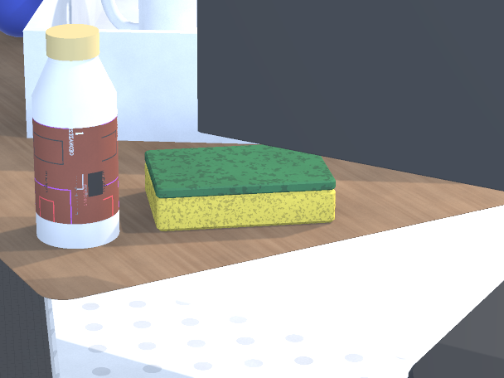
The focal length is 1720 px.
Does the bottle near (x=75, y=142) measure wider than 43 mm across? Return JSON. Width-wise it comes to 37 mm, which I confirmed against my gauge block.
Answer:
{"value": false}
